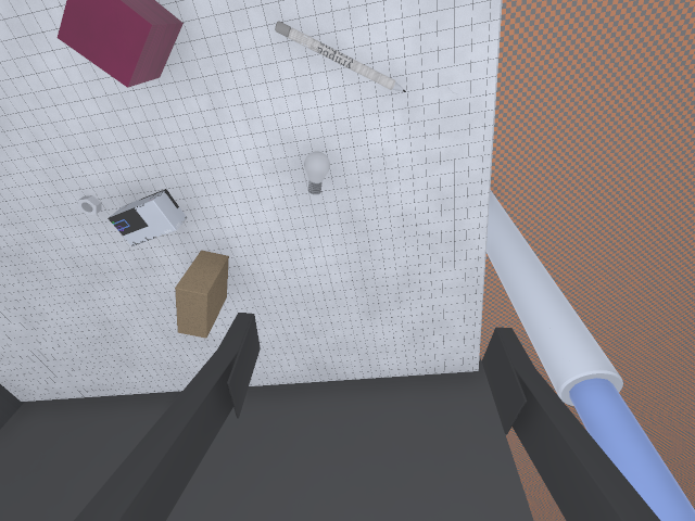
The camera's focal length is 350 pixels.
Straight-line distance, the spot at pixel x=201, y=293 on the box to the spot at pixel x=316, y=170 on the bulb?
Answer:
182 mm
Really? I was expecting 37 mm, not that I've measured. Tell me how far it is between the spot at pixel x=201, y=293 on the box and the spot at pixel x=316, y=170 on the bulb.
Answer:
182 mm
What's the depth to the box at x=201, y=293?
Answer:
383 mm
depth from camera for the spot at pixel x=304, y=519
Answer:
430 mm
